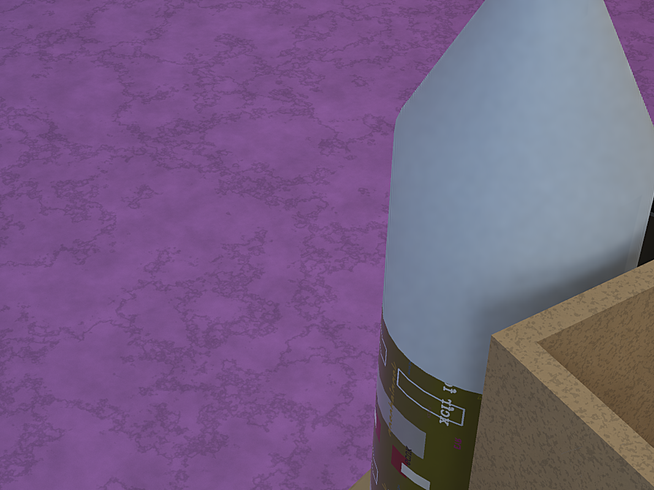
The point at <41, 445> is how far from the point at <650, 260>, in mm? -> Around 1027 millimeters.
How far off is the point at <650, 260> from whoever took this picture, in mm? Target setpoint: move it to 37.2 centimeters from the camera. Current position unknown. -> Around 634 millimeters.
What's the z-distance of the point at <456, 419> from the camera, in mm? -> Around 430 millimeters.
